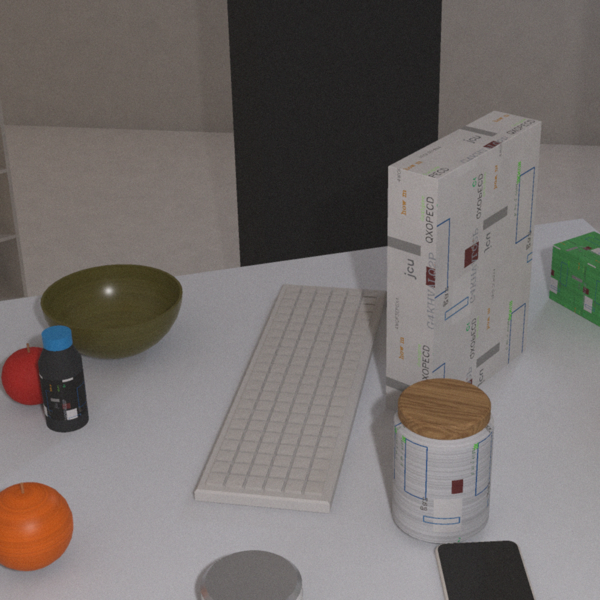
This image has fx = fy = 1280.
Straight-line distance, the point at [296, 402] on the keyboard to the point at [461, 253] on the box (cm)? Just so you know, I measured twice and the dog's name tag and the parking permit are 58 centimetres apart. 23.4 centimetres.
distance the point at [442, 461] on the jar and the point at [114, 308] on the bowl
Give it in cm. 56.6 centimetres.
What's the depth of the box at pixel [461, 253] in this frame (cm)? 127.4 centimetres.
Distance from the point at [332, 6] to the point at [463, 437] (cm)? 131.8 centimetres.
